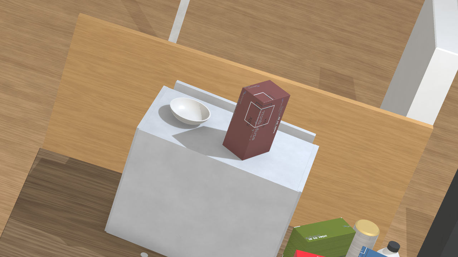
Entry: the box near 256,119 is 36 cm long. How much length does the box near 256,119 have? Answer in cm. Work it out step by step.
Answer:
Actual size = 36.0 cm (your figure)
No estimate is needed, so the answer is 36.0 cm.
